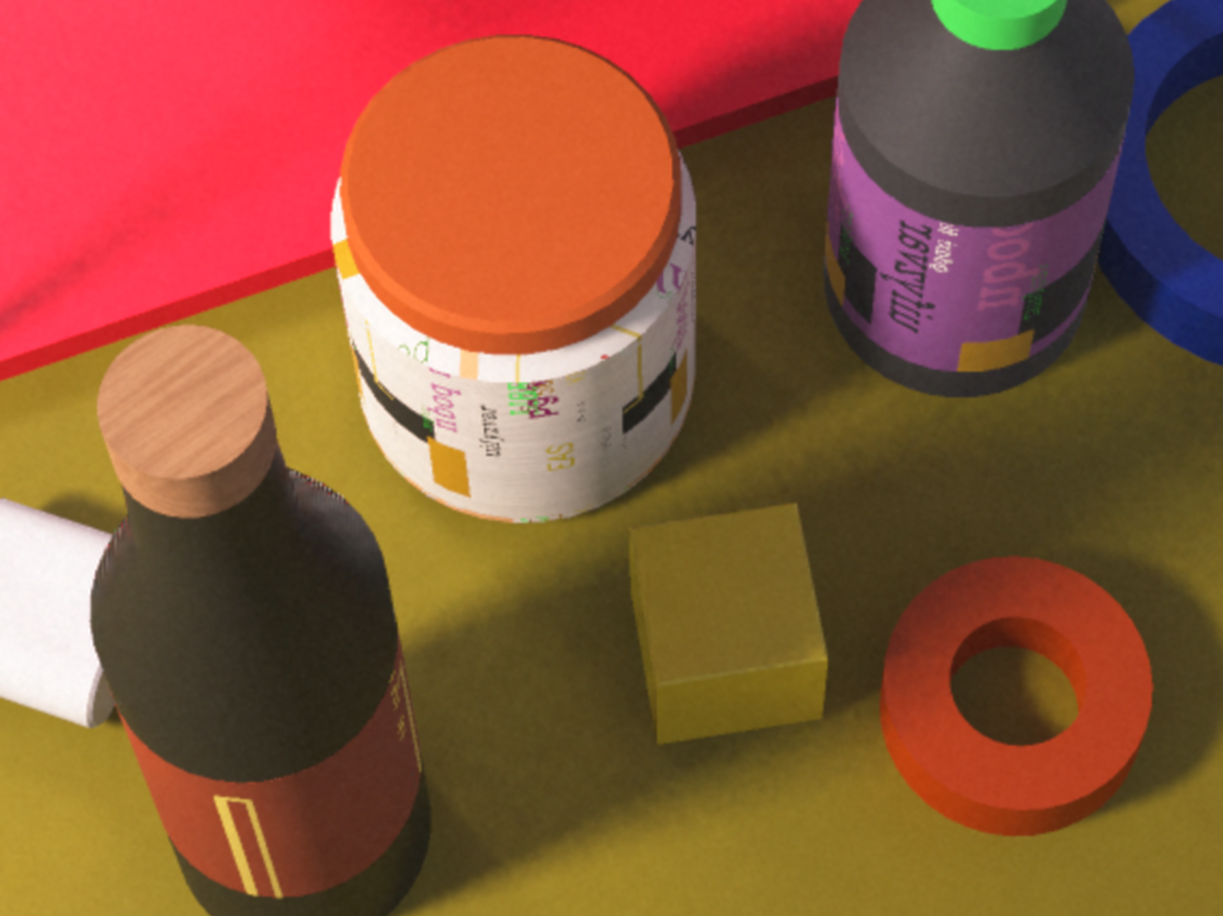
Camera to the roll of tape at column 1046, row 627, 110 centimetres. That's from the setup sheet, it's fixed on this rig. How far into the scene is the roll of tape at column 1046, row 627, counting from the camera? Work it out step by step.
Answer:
Depth ≈ 110.0 cm (from the question)
So the depth is 110.0 cm.
